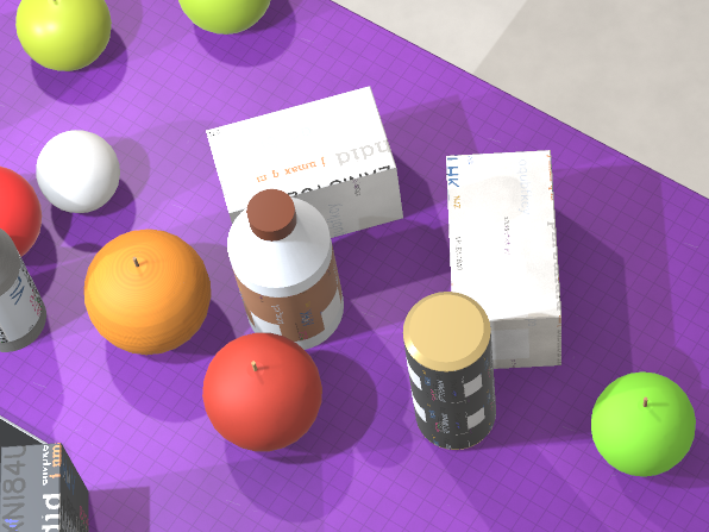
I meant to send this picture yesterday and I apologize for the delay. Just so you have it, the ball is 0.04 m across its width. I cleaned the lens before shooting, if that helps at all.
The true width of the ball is 0.04 m.
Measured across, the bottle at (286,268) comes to 0.05 m.
